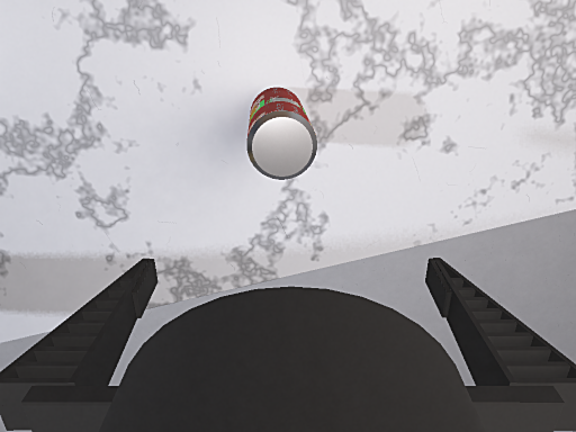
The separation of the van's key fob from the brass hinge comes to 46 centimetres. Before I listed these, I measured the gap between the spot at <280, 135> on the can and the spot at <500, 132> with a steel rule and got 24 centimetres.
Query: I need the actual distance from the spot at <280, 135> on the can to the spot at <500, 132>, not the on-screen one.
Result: 24 centimetres
